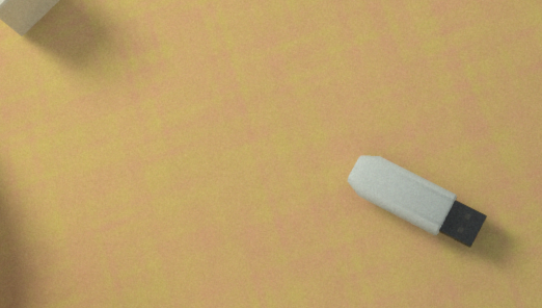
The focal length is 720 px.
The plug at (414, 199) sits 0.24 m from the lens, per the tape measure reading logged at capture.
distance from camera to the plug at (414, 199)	0.24 m
